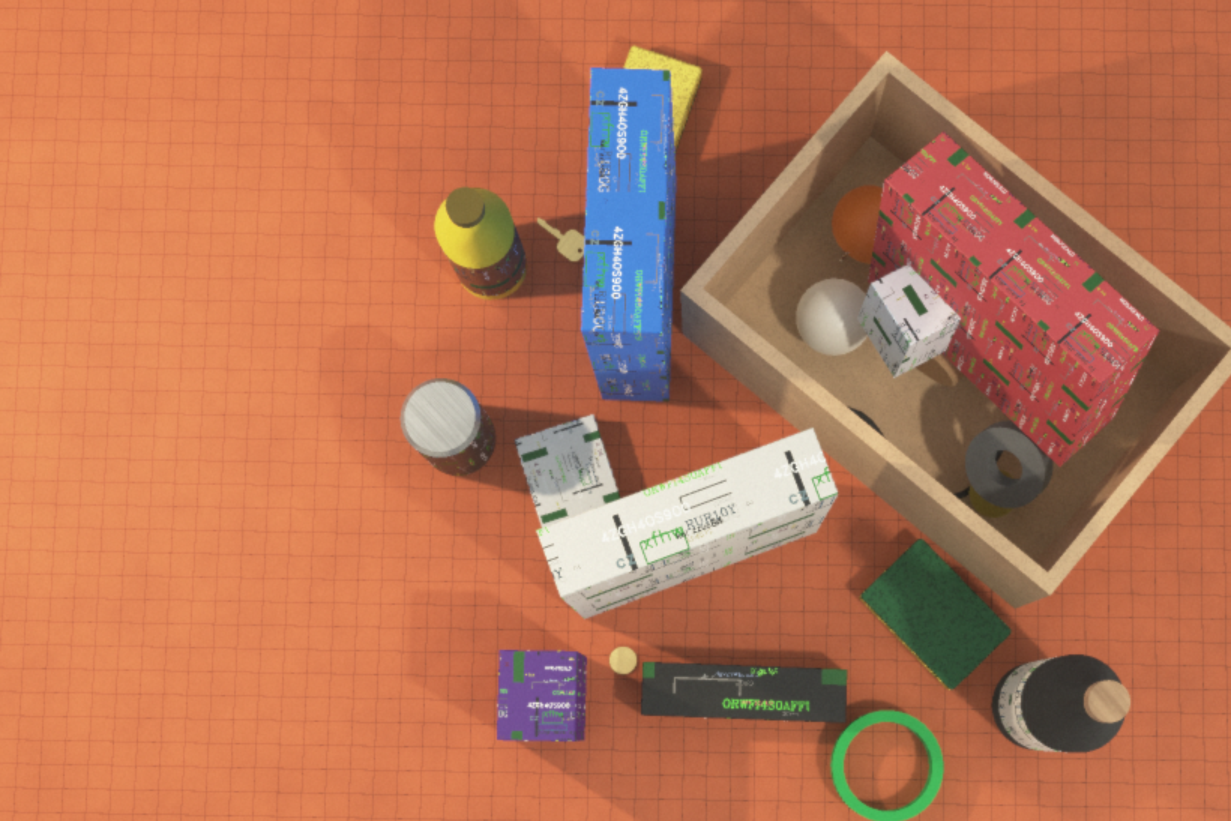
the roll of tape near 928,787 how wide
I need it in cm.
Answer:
Roughly 10 cm.
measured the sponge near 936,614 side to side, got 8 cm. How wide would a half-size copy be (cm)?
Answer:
4 cm.
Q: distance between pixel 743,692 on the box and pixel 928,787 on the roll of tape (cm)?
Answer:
Roughly 19 cm.
